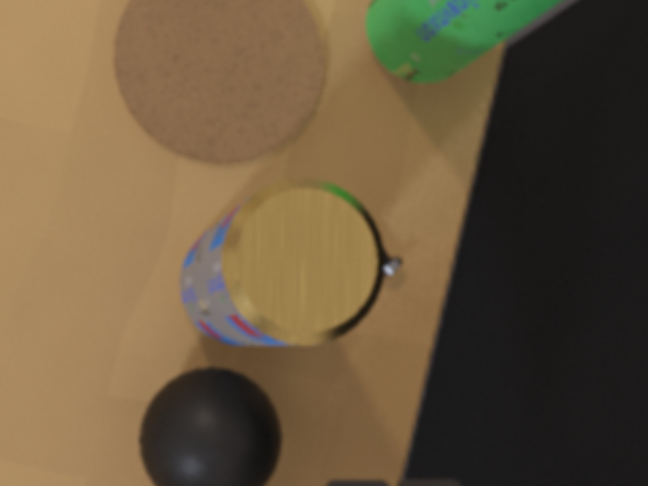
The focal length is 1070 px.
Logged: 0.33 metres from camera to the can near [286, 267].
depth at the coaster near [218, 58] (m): 0.463
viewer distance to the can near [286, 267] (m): 0.33
